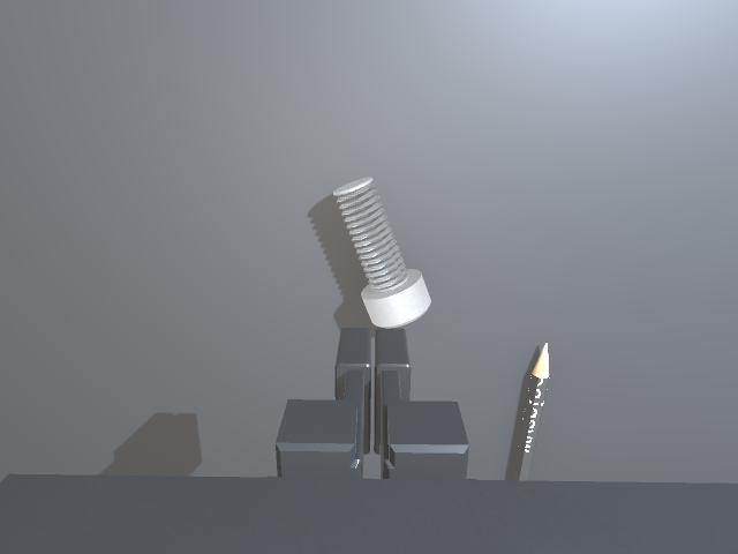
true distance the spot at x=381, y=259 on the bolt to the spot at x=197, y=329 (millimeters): 109
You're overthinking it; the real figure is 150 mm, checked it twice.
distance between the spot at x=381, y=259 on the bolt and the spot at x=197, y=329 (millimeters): 150
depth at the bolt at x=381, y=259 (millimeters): 332
